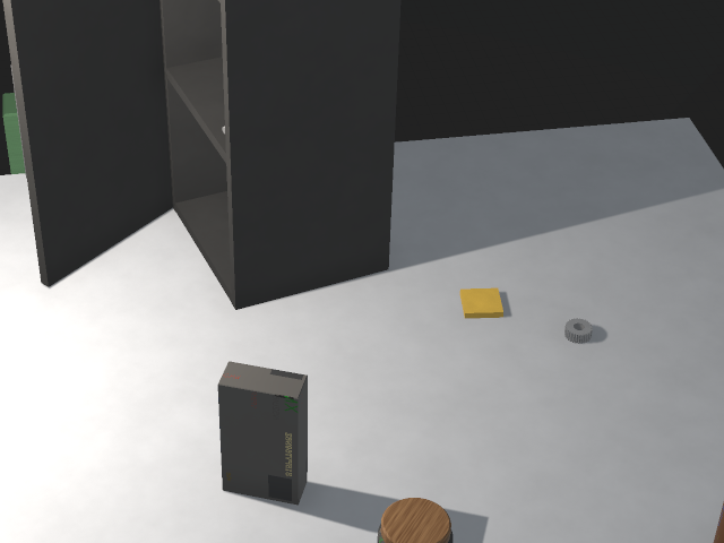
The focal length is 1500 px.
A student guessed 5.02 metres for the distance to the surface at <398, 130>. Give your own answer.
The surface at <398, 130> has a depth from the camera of 3.87 metres.
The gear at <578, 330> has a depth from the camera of 1.89 metres.
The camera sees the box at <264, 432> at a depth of 1.61 metres.
